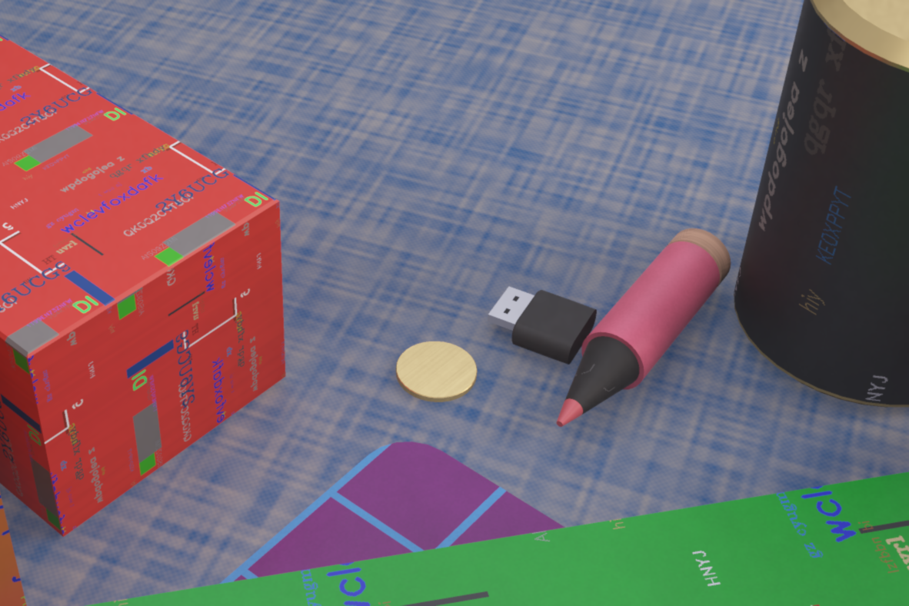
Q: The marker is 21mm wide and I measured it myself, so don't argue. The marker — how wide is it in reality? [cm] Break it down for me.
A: Real size ≈ 2.1 cm, as given
No estimate is needed, so the answer is 2.1 cm.
